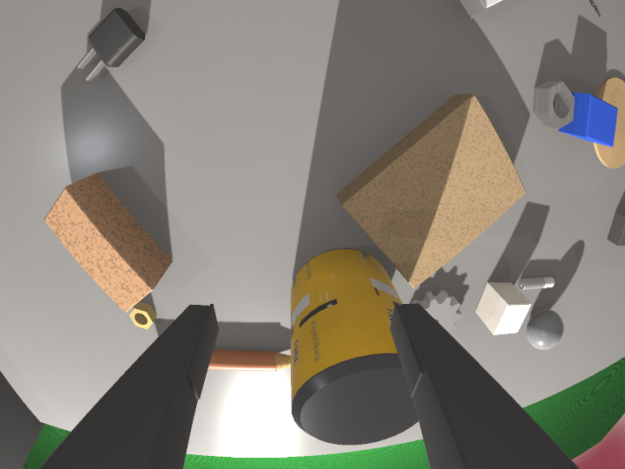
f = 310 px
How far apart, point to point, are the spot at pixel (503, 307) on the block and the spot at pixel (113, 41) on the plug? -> 0.335 m
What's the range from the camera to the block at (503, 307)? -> 0.212 m
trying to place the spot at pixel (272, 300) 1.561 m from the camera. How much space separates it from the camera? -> 0.231 m
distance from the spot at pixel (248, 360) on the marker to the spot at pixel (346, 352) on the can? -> 0.141 m
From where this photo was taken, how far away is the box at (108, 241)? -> 0.163 m
